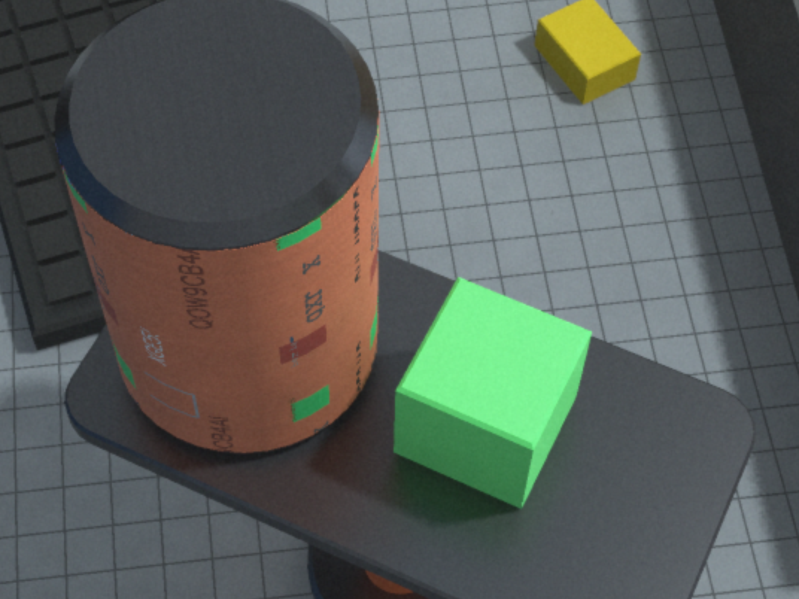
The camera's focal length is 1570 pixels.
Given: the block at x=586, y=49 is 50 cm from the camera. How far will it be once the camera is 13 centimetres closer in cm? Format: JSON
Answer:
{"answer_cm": 37}
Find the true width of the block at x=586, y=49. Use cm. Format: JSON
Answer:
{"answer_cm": 3.2}
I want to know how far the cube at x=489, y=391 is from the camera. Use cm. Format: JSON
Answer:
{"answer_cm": 31.6}
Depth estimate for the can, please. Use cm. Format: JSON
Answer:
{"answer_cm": 26.9}
